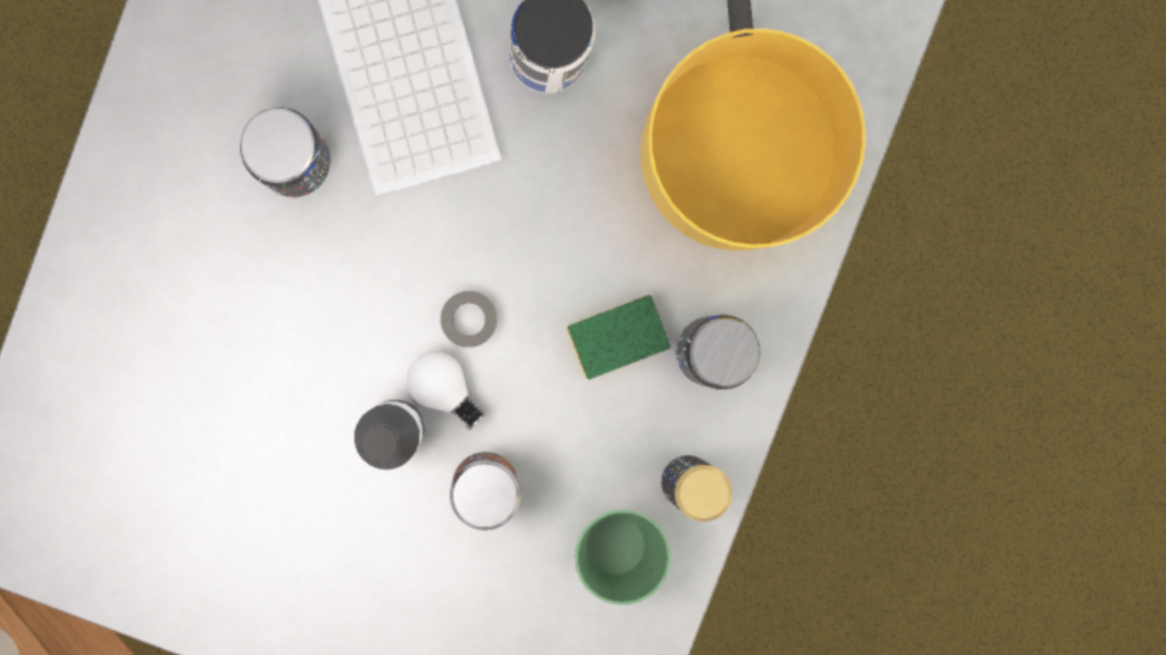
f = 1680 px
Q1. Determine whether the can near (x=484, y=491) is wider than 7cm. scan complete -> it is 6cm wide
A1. No

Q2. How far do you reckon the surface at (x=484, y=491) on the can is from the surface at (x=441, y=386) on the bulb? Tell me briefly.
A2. It comes to 12cm.

